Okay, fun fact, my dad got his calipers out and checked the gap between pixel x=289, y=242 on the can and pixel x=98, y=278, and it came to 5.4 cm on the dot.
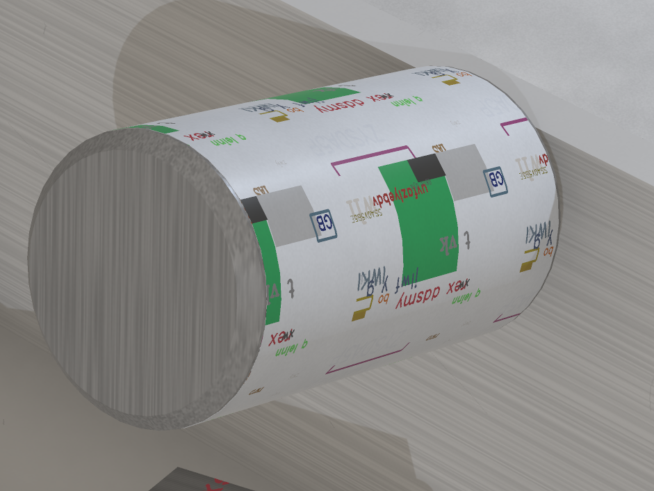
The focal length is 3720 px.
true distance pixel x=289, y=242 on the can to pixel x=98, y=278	5.4 cm
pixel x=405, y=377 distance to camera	116.9 cm
